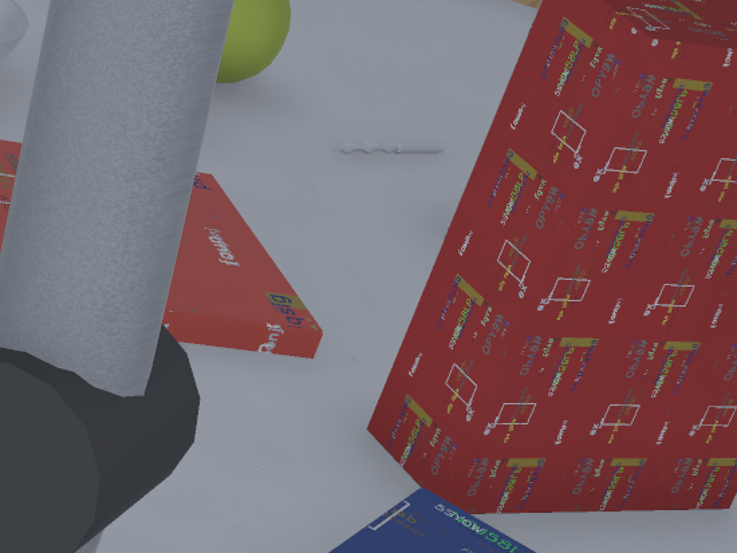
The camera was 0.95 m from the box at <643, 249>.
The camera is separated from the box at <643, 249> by 0.95 m.
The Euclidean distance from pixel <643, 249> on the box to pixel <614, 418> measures 0.079 m.
